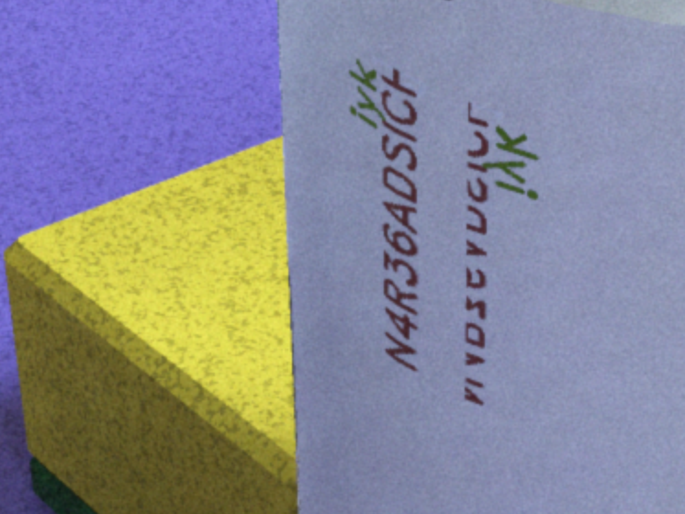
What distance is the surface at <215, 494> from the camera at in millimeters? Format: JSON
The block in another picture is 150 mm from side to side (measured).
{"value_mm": 253}
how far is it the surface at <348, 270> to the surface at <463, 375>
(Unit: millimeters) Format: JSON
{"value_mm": 13}
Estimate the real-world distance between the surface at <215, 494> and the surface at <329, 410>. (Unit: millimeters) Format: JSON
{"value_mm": 84}
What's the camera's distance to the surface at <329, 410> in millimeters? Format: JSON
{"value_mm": 172}
